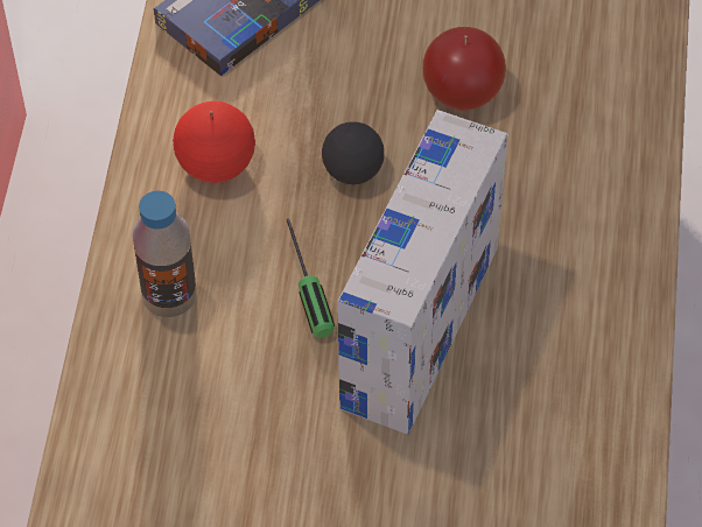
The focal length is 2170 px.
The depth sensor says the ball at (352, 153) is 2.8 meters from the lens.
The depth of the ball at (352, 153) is 2.8 meters.
